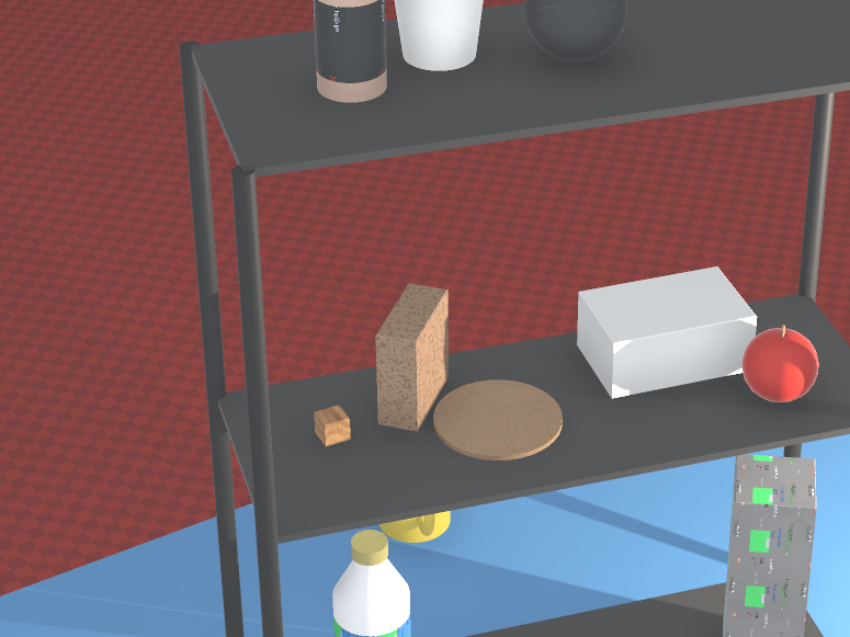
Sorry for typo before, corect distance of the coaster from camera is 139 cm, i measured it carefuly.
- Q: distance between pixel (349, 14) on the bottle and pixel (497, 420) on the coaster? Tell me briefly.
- Straight line: 31 cm.
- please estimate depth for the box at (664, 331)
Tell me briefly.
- It's 141 cm away.
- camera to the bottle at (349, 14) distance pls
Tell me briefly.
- It's 120 cm away.
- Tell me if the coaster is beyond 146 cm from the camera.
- no
